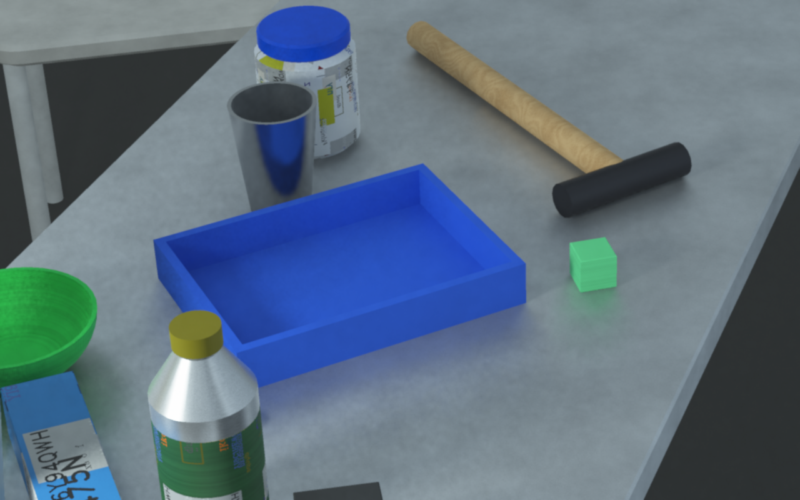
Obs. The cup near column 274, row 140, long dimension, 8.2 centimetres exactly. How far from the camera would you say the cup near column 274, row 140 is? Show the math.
Real size ≈ 8.2 cm (given)
Endpoints: (267, 81), (294, 199)
Size in the image = √((294 − 267)² + (199 − 81)²) = 121 px
Focal length ≈ 2000 px
Depth = focal length × real size / size in the image = 2000 × 8.2 / 121 = 135.5 cm
